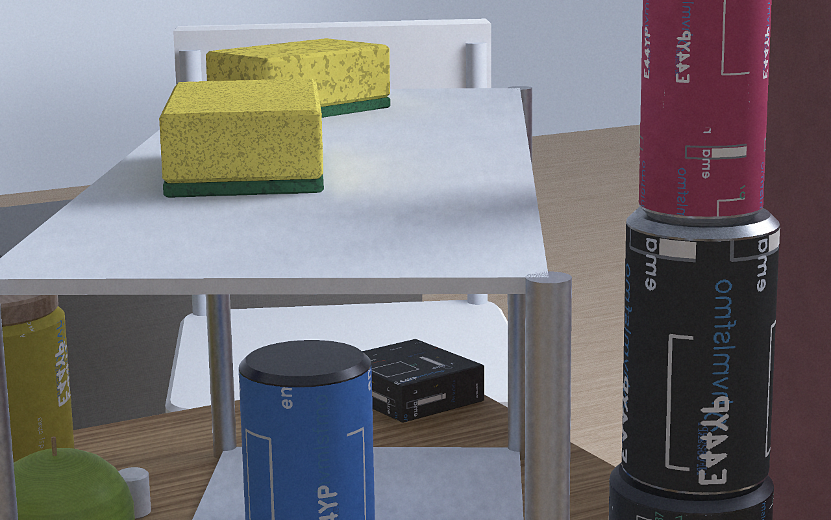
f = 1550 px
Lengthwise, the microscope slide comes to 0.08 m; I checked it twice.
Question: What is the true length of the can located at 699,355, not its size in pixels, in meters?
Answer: It's 0.12 m long.

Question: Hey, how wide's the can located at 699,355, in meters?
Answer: Something like 0.06 m.

